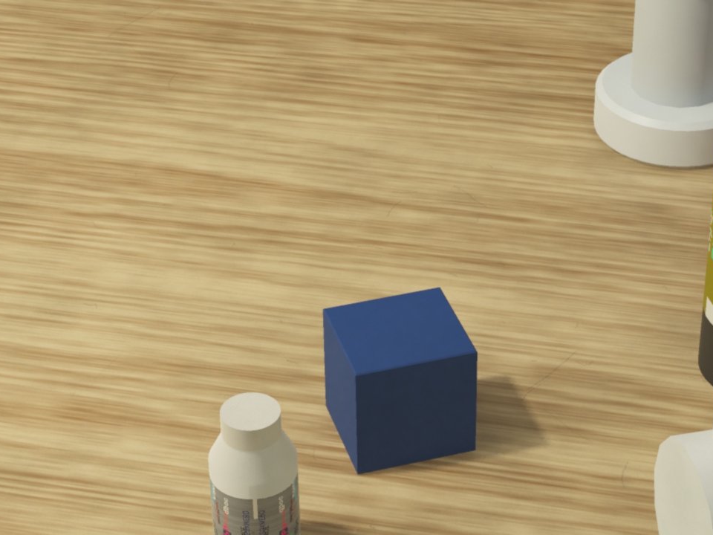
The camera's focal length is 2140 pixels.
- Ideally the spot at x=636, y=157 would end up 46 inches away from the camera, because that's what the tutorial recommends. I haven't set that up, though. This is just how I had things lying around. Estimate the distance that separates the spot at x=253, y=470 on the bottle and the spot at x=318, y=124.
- roughly 17.9 inches
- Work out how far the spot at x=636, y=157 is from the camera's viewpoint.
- roughly 55.5 inches
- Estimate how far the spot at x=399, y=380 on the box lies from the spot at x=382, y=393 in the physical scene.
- roughly 0.5 inches
